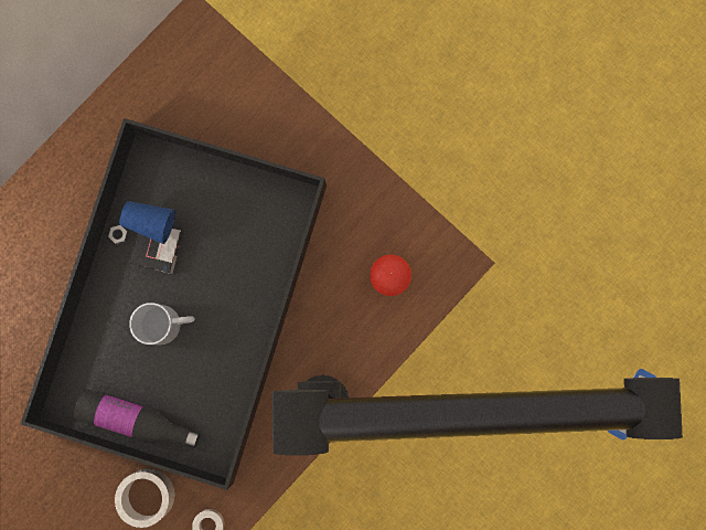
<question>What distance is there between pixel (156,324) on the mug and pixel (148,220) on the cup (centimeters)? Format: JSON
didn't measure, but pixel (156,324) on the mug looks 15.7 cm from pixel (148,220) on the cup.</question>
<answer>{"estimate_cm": 20.9}</answer>
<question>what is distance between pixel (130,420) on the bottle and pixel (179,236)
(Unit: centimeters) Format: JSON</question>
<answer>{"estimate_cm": 35.5}</answer>
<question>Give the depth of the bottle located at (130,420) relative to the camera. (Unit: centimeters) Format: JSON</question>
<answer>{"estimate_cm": 158.2}</answer>
